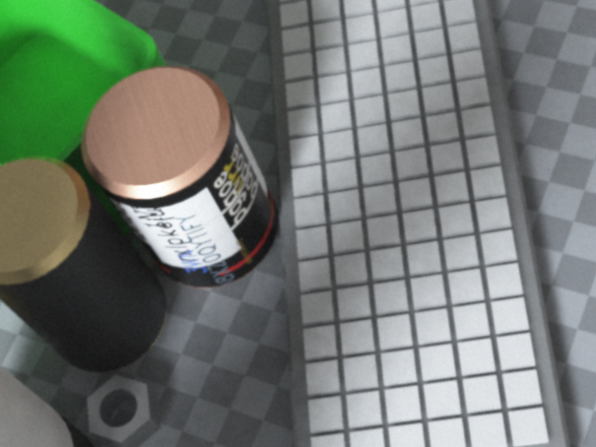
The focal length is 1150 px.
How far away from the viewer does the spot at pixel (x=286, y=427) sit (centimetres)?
approximately 57.7cm
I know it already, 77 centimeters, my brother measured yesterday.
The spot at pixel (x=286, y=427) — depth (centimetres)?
77cm
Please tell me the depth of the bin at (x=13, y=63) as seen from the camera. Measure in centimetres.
approximately 96.5cm
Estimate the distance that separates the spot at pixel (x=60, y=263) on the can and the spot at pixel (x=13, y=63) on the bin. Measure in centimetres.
approximately 34cm
